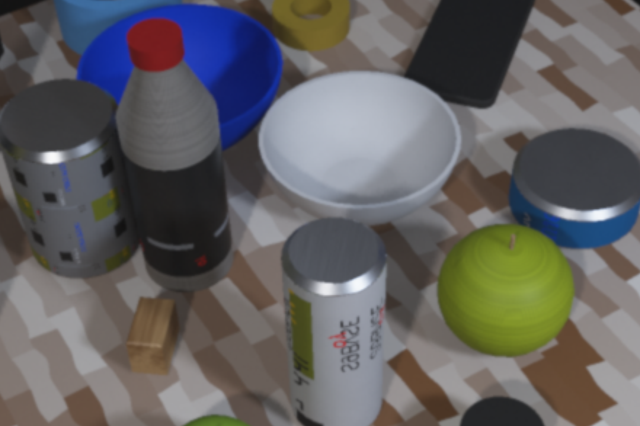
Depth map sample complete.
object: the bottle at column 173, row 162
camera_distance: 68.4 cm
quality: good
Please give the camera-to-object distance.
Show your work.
Depth = 68.4 cm (given)
There's nothing to calculate: the depth is 68.4 cm.
